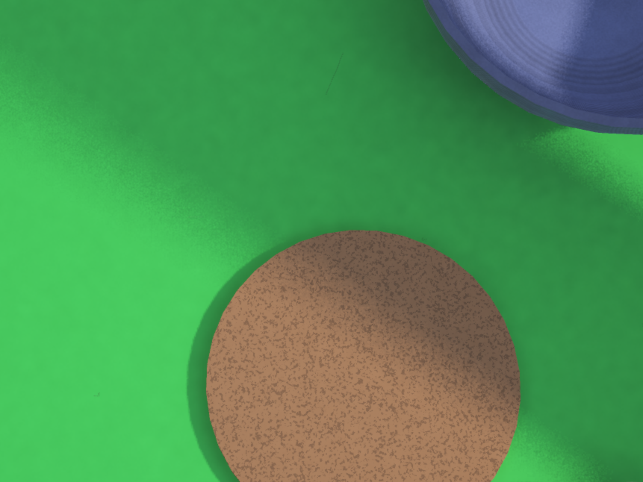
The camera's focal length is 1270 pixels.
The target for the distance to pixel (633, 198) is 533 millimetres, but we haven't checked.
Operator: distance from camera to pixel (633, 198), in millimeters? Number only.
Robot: 423
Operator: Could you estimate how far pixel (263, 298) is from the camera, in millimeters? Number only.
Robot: 403
